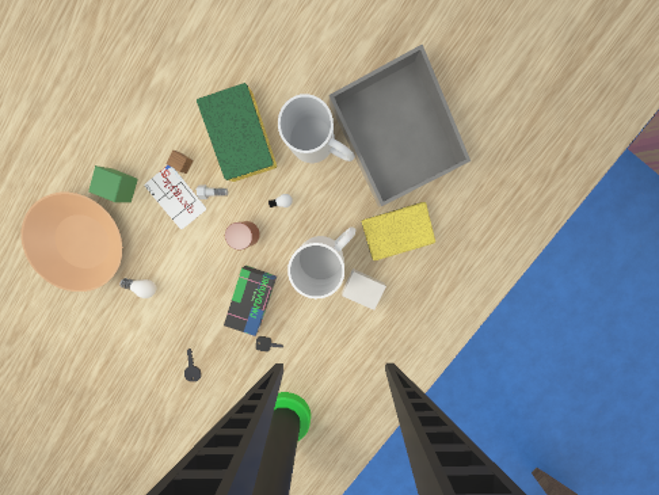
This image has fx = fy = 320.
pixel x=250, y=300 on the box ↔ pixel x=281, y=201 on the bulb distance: 6.3 inches
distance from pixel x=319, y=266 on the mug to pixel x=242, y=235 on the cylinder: 5 inches
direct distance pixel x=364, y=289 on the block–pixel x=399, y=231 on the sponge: 4.1 inches
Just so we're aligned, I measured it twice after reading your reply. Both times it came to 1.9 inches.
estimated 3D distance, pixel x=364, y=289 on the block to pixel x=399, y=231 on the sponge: 1.9 inches
